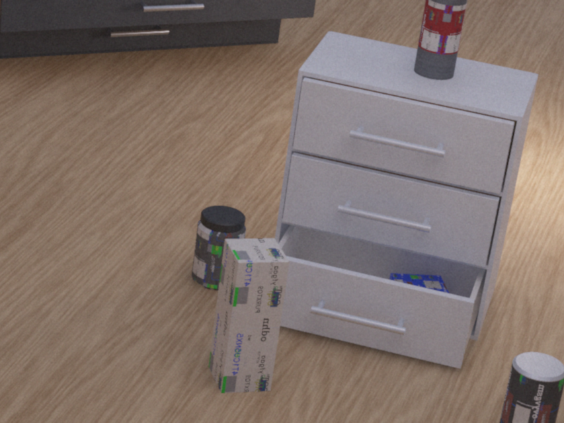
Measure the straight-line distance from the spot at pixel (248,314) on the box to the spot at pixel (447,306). 0.32m.
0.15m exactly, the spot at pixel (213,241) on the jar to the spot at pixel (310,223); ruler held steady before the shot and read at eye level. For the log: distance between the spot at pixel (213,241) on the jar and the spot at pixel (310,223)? 0.15m.
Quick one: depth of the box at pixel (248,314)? 2.34m.
